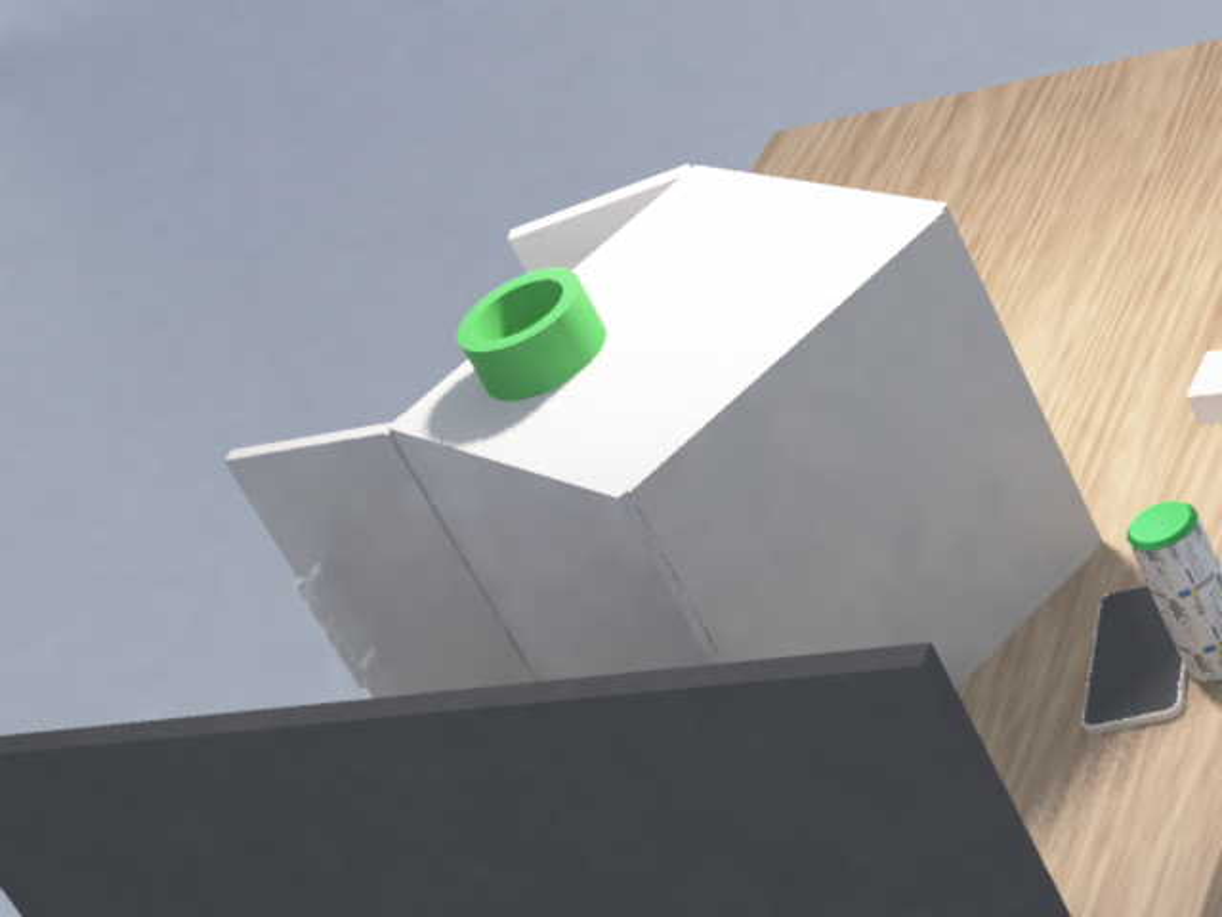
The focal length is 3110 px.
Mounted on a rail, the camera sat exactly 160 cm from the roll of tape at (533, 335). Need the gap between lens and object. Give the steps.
Distance = 160.0 cm (given)
No estimate is needed, so the answer is 160.0 cm.
